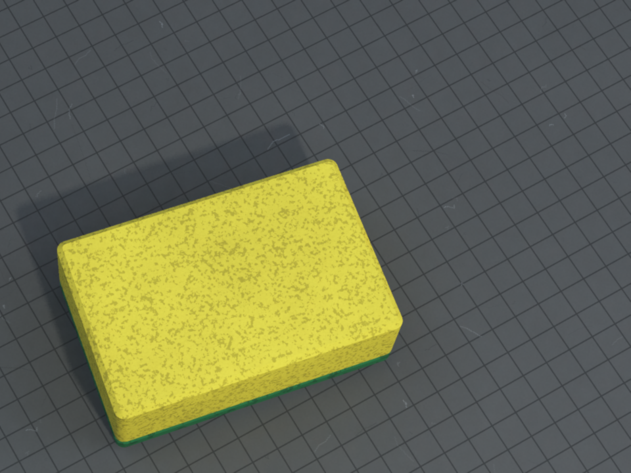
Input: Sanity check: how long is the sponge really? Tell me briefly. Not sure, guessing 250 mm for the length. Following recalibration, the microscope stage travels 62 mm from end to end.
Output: Along its longest axis, the sponge measures 110 mm.
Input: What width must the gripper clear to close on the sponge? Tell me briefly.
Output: The physical width of the sponge comes out to 76 mm.
